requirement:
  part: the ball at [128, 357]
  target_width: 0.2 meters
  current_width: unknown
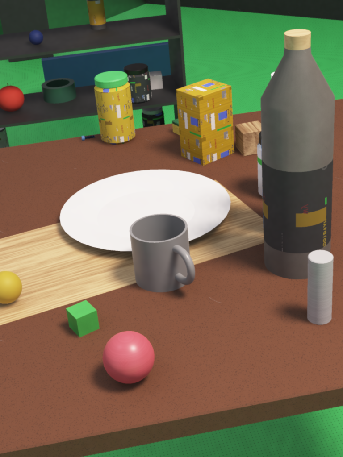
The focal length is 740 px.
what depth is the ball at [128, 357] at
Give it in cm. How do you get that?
True size ≈ 5.6 cm
Edge pixels: (110, 375), (147, 338)
Apparent size = √((147 - 110)² + (375 - 338)²) = 52 px
Distance = focal length × true size / apparent size = 740 × 5.6 / 52 = 79.7 cm
